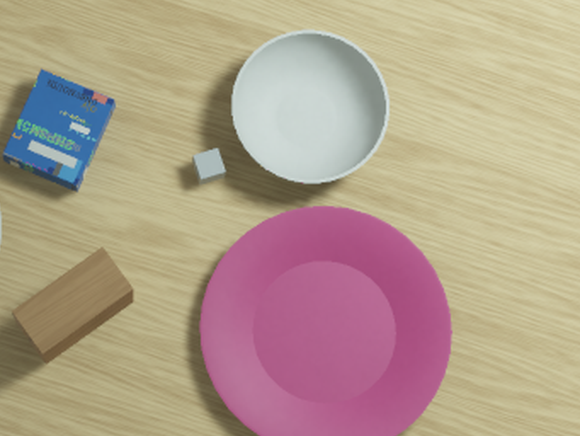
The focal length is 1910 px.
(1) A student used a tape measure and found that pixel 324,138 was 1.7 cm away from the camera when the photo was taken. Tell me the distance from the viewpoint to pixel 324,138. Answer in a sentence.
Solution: About 1.7 metres, going by the photo. Is 1.7 cm a typo?
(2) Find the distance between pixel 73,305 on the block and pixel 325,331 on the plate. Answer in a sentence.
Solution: They're about 0.23 metres apart.
